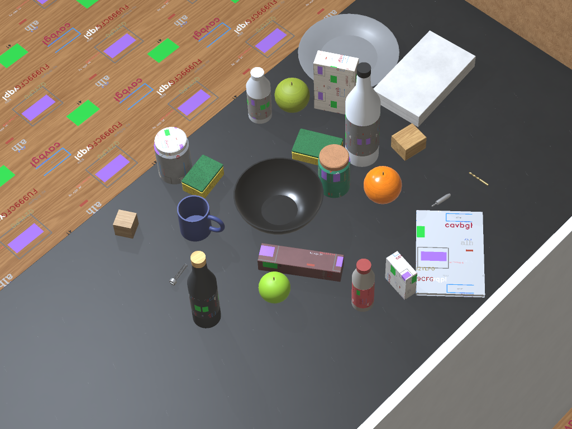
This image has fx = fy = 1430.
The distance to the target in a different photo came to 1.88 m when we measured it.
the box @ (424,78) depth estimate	3.31 m
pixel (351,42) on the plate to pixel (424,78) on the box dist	0.22 m
